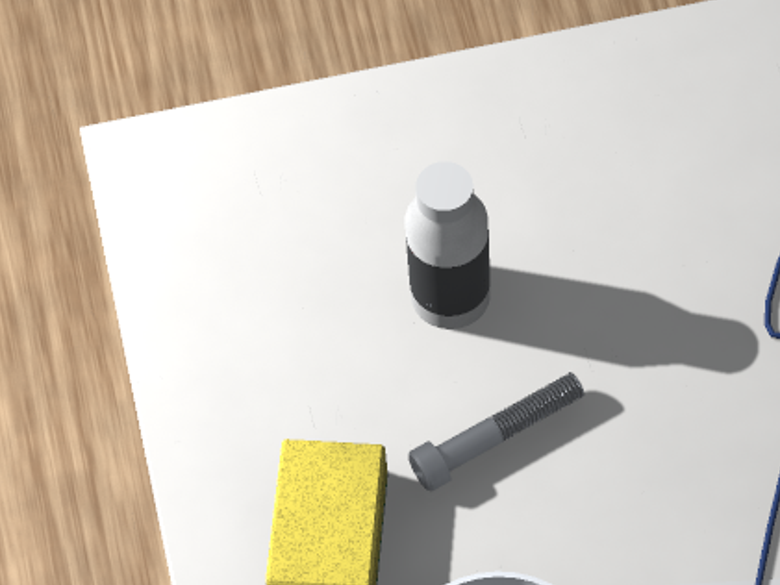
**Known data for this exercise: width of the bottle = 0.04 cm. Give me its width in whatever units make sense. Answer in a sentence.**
I think there's been a mix-up: it looks like 0.04 m, not 0.04 cm.

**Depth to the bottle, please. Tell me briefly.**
Estimated at 1.49 m.

